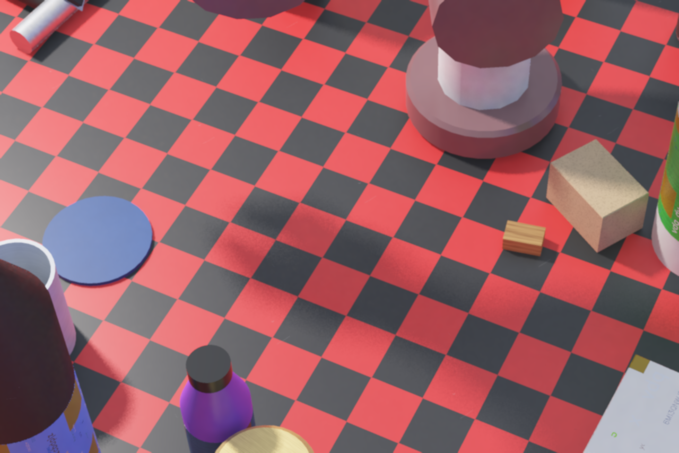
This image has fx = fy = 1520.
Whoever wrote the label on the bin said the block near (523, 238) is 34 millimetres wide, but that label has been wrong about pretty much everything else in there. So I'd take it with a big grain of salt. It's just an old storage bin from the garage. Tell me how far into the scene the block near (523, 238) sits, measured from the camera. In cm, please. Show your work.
Physical size ≈ 3.2 cm
Edge pixels: (504, 234), (543, 242)
Size in the image = √((543 − 504)² + (242 − 234)²) = 40 px
Depth = focal length × physical size / size in the image = 1520 × 3.2 / 40 = 121.6 cm
